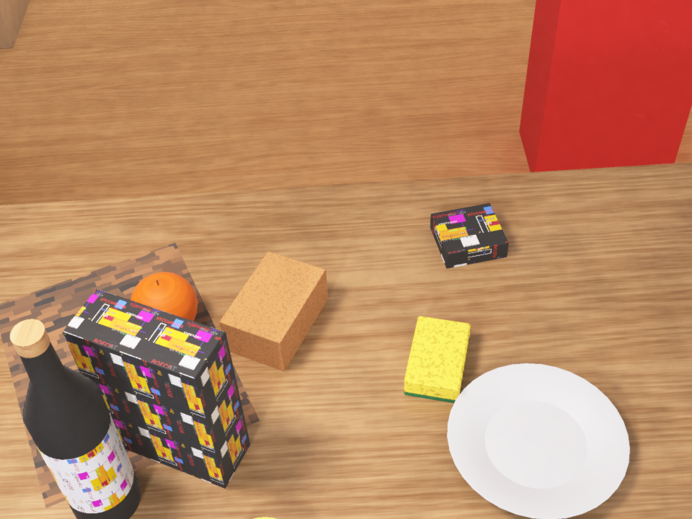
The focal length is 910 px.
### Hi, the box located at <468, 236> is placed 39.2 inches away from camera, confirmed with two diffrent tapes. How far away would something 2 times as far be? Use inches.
78.4 inches.

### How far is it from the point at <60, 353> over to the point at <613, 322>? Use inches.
22.4 inches.

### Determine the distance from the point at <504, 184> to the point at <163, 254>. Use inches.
16 inches.

